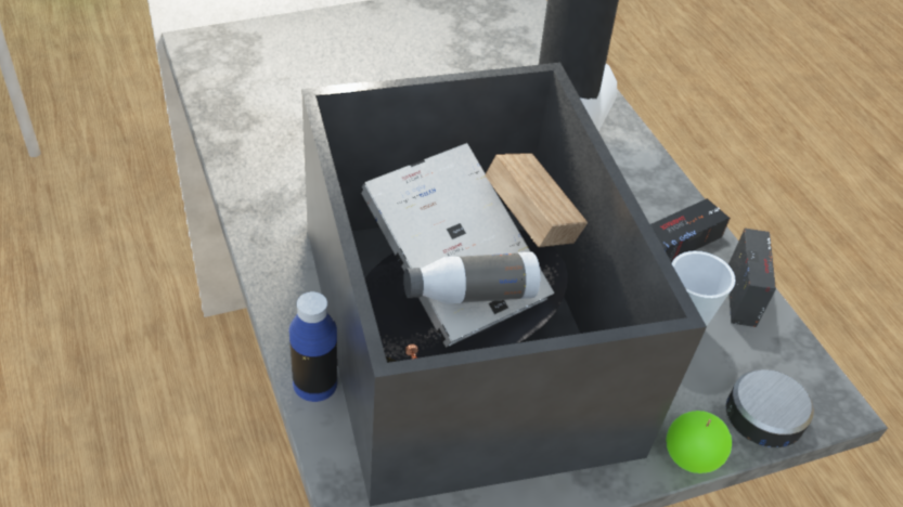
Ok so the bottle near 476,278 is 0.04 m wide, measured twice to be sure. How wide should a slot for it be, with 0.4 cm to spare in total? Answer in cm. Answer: It works out to 4.4 cm.
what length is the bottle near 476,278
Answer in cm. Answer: Along its longest axis, the bottle near 476,278 measures 12 cm.
